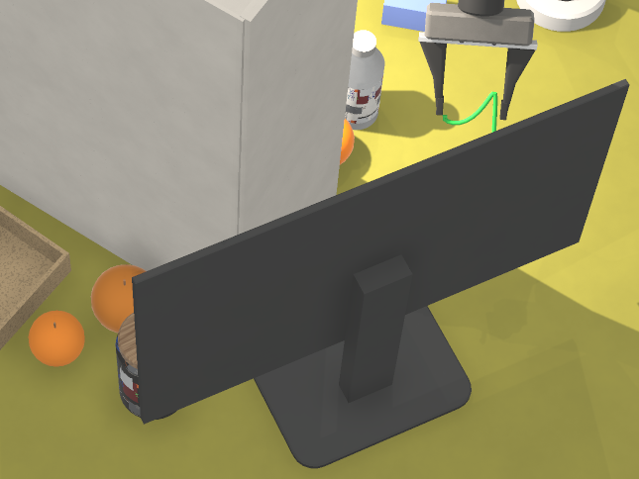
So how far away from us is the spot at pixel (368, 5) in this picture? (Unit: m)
2.68 m
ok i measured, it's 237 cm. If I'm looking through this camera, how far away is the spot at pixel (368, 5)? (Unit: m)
2.37 m
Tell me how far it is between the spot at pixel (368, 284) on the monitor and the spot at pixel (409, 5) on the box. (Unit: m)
0.5 m
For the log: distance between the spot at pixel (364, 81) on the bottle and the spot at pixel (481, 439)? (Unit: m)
0.39 m
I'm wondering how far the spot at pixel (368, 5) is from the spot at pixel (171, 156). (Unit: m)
0.49 m
